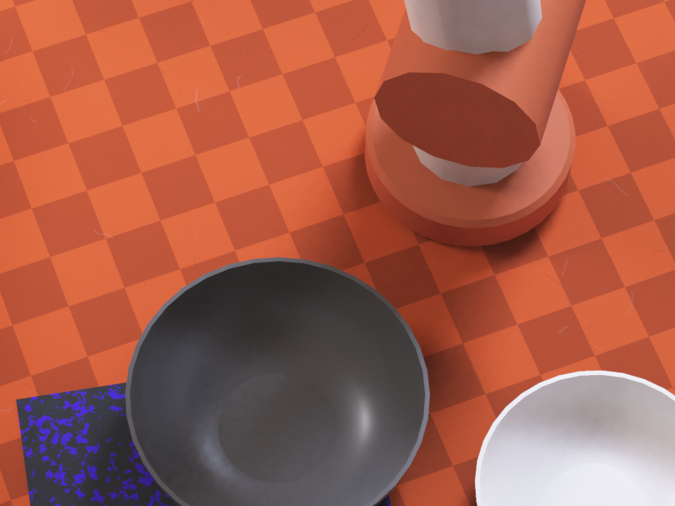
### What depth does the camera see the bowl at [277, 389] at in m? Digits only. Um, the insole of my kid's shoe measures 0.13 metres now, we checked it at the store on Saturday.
1.74

